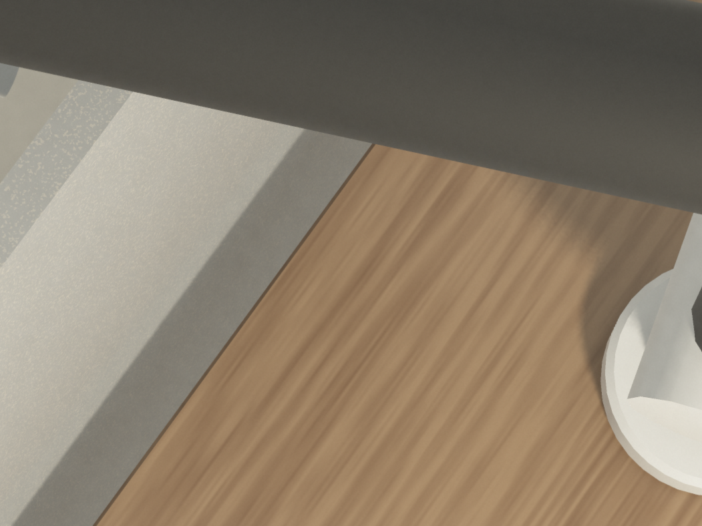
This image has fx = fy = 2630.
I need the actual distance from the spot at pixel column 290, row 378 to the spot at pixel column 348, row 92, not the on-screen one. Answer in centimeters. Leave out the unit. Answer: 48.2
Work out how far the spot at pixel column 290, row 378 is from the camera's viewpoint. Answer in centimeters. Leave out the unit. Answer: 132.2
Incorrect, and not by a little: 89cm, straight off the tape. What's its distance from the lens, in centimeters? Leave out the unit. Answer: 89
